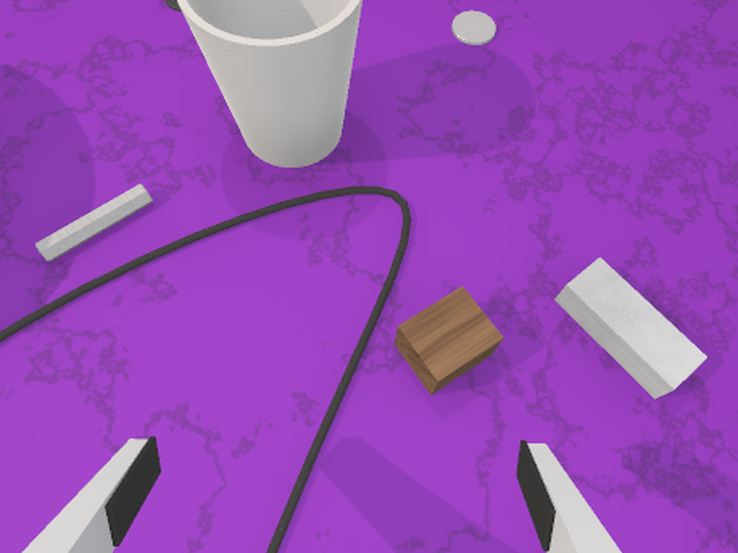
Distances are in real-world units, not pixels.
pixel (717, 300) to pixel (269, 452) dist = 200 millimetres.
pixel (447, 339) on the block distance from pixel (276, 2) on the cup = 161 millimetres.
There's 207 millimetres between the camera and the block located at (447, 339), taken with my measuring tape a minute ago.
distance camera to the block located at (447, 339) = 207 millimetres.
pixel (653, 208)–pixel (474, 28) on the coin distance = 134 millimetres.
